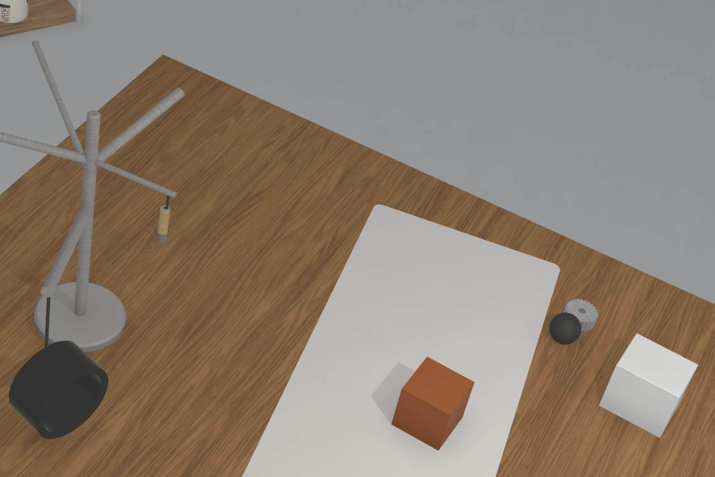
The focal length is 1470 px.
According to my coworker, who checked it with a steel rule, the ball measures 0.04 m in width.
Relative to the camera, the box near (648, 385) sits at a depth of 1.75 m.
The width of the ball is 0.04 m.
